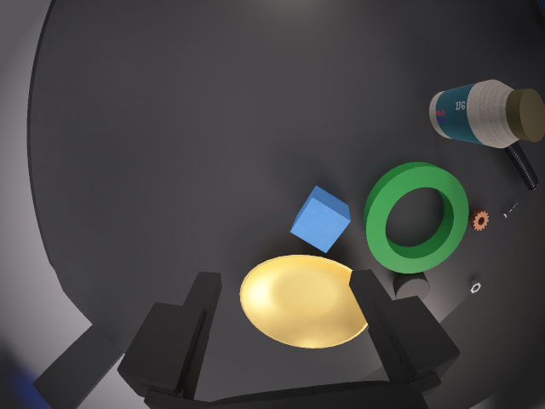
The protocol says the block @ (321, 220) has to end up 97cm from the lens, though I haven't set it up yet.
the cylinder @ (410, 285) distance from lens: 20cm
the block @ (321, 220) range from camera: 19cm
